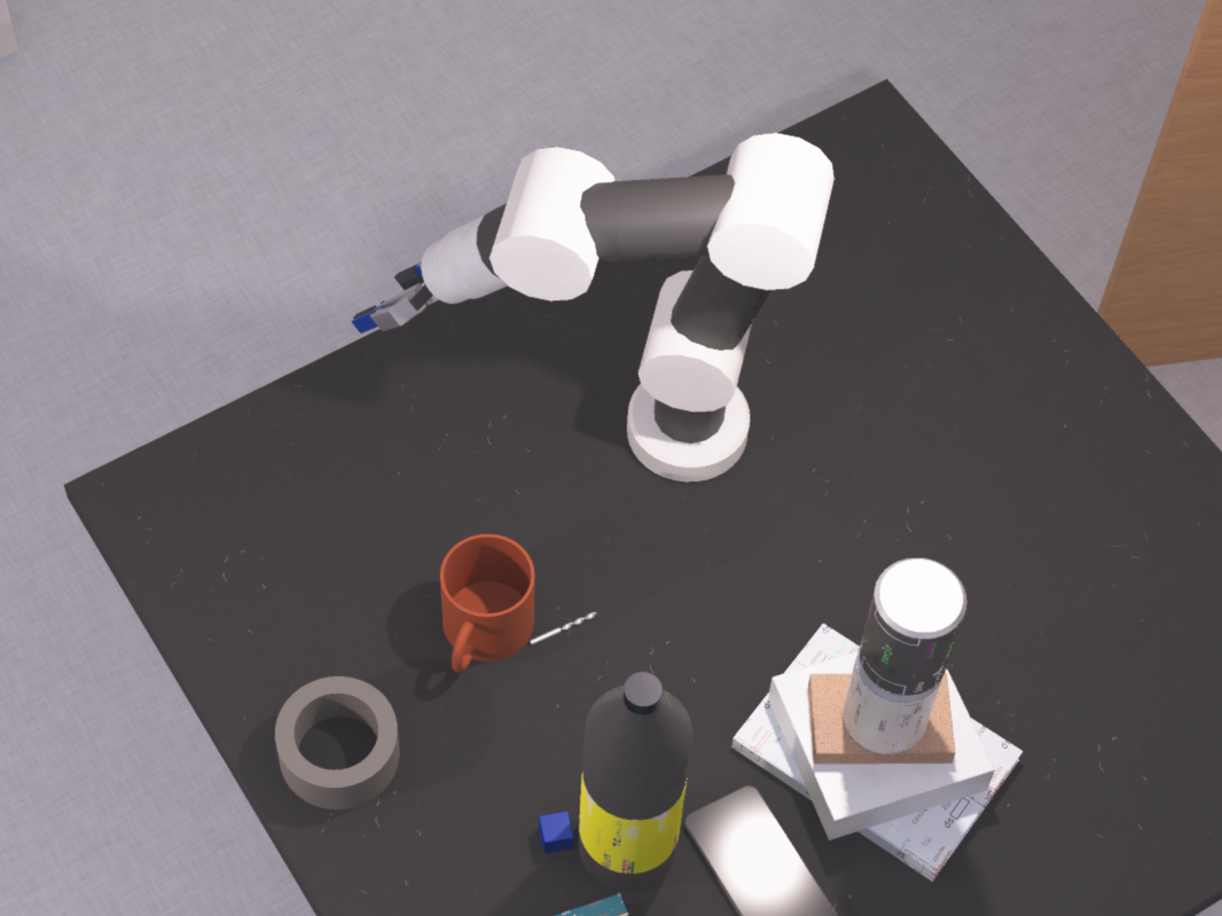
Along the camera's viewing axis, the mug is 2.32 m out.
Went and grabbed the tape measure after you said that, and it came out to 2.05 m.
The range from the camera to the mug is 2.05 m.
